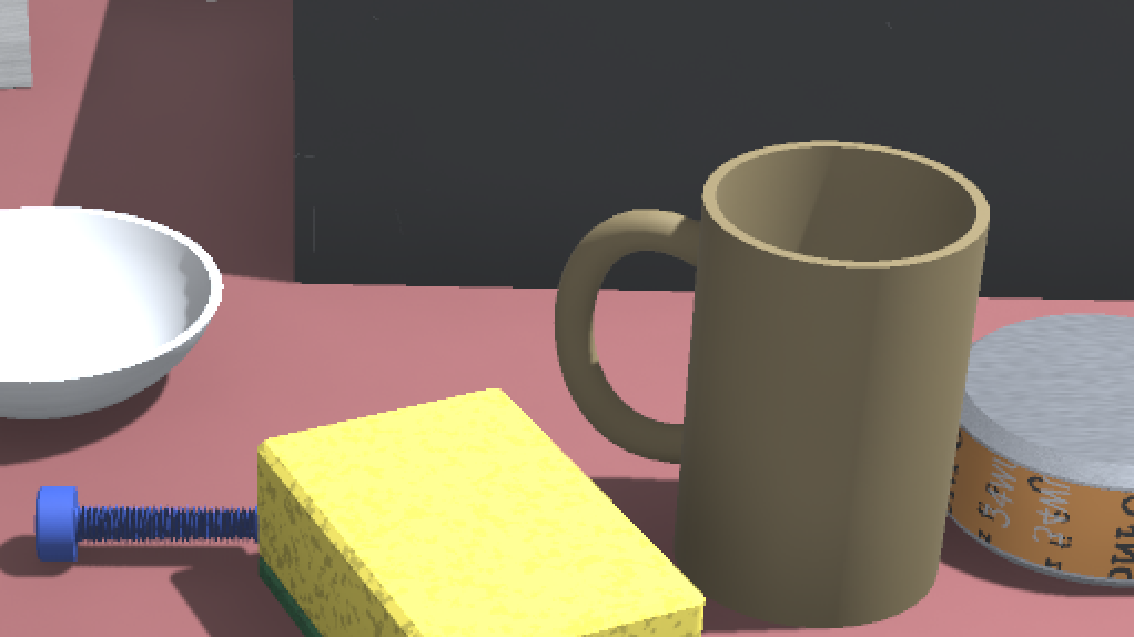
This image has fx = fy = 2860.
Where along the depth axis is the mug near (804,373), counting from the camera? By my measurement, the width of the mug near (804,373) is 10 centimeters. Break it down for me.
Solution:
True size = 10.0 cm (your figure)
Edge pixels: (556, 344), (962, 404)
Size in pixels = √((962 - 556)² + (404 - 344)²) = 410 px
Distance from the camera = focal length · true size / size in pixels = 2860 · 10.0 / 410 = 69.8 cm
